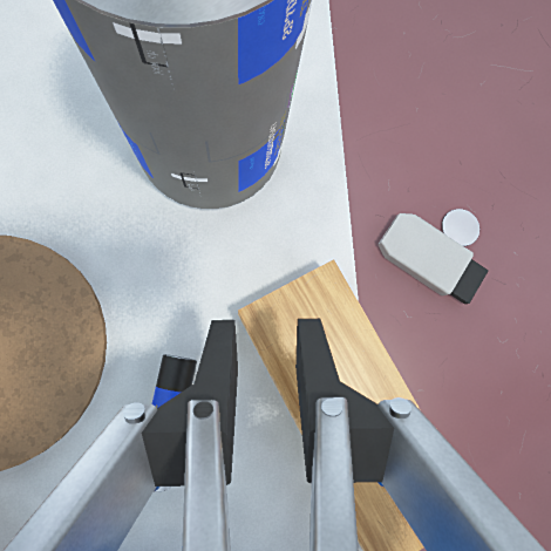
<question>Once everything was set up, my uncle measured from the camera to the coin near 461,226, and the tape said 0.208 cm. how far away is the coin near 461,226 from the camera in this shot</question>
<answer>Roughly 0.208 m. The 0.208 cm figure must have the wrong number or unit.</answer>
